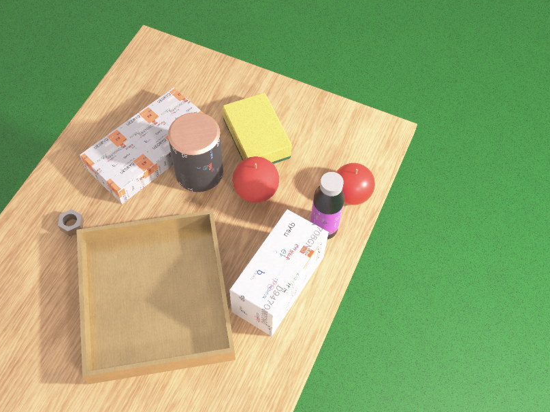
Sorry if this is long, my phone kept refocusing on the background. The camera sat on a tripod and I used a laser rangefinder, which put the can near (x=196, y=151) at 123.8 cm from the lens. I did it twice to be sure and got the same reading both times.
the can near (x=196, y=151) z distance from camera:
123.8 cm
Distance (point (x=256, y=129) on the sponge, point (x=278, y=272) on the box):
35.3 cm
